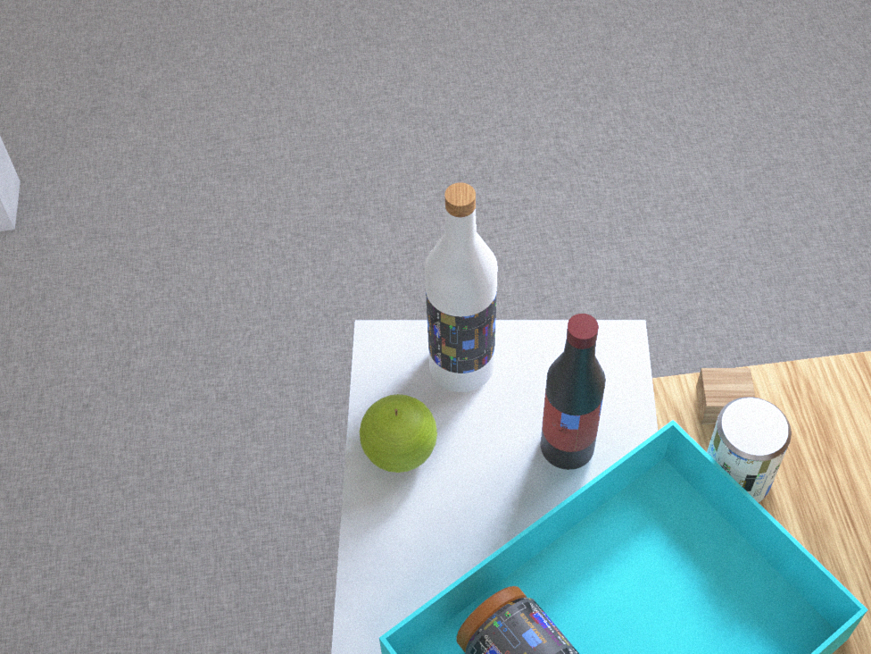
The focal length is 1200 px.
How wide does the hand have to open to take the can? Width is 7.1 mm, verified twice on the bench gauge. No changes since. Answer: I think there's been a mix-up: it looks like 7.1 cm, not 7.1 mm.
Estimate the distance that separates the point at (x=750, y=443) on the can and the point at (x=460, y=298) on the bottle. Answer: 32.5 cm
